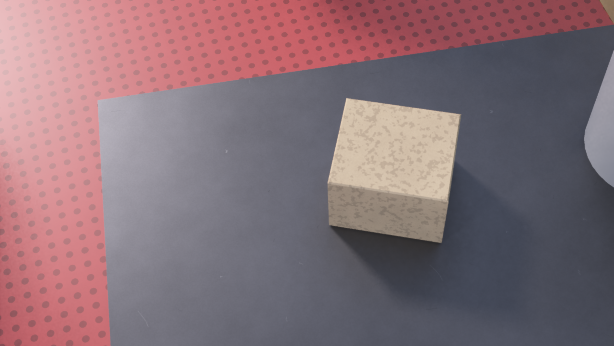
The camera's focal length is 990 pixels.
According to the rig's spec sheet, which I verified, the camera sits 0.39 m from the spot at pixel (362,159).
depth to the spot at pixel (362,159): 0.39 m
